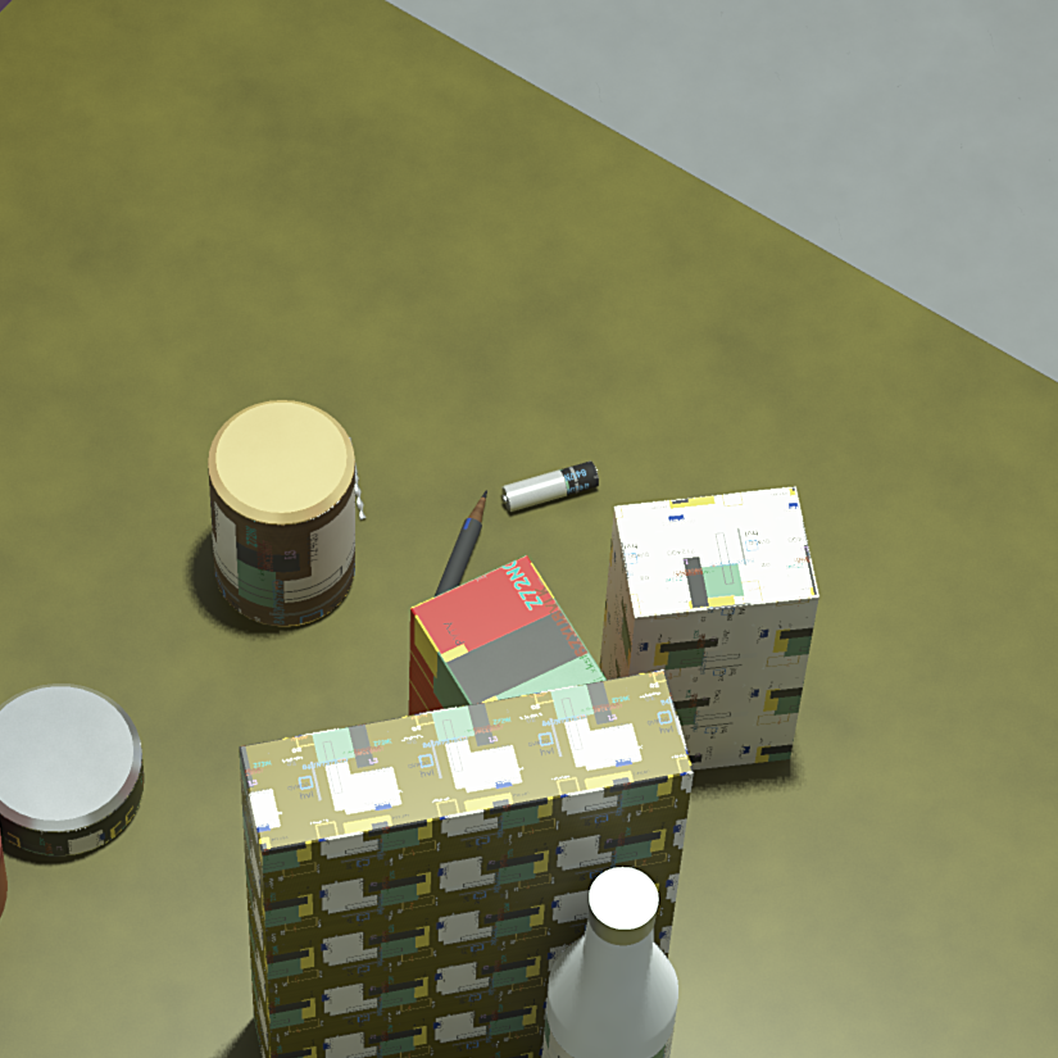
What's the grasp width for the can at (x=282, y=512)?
Edge to edge, the can at (x=282, y=512) spans 7 centimeters.
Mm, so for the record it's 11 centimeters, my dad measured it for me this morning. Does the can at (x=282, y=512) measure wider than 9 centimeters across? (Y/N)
Y
